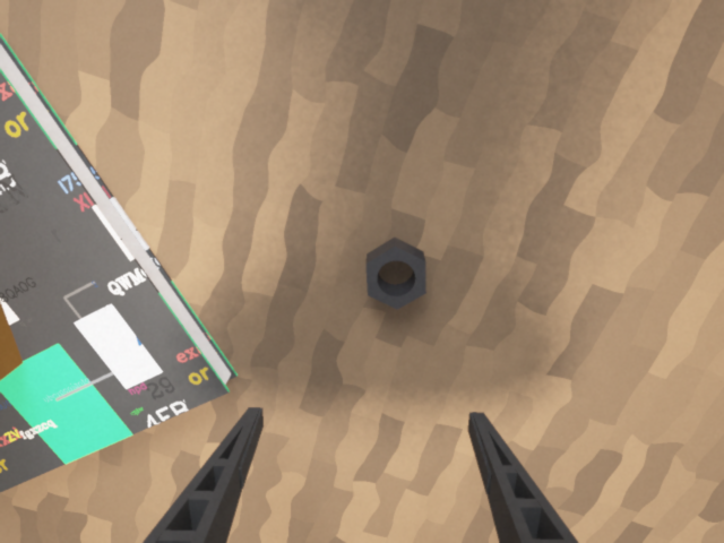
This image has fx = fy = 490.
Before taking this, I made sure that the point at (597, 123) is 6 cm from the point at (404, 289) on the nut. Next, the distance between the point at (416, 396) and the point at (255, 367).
4.8 cm
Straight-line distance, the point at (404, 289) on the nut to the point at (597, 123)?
6 cm
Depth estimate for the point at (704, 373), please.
13.7 cm
